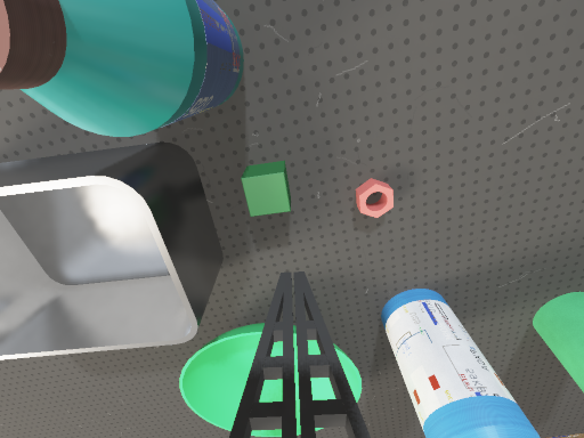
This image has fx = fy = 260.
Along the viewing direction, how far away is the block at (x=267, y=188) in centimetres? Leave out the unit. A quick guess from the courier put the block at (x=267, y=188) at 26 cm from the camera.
18

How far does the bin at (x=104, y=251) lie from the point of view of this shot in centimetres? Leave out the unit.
24

